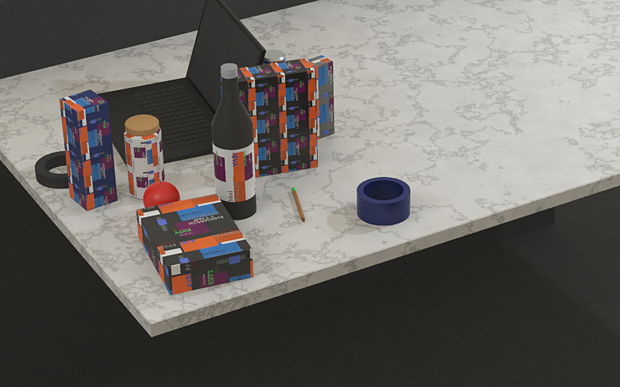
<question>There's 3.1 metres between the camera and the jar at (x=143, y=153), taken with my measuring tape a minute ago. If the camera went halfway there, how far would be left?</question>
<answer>1.55 metres</answer>
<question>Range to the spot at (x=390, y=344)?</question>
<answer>4.17 metres</answer>
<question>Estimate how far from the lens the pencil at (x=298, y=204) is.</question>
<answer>3.11 metres</answer>
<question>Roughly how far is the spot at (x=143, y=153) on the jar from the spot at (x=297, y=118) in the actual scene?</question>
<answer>0.3 metres</answer>
